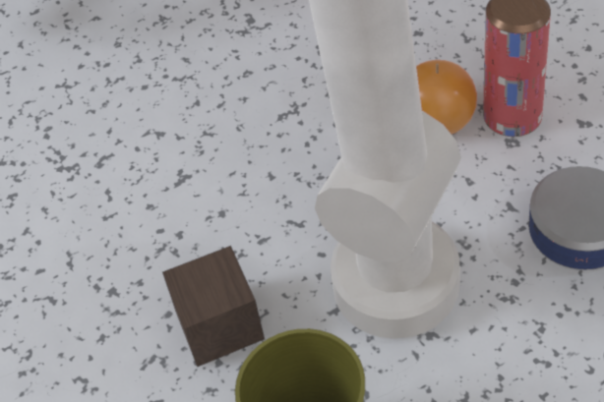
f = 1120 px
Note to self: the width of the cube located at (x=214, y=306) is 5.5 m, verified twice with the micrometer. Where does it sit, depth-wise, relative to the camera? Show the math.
5.5 m can't be right, so I'll go by the picture.
Physical size ≈ 5.5 cm
Endpoints: (179, 319), (251, 291)
Size in pixels = √((251 − 179)² + (319 − 291)²) = 77 px
Distance from the camera = focal length × physical size ÷ size in pixels = 1120 × 5.5 ÷ 77 = 80.0 cm
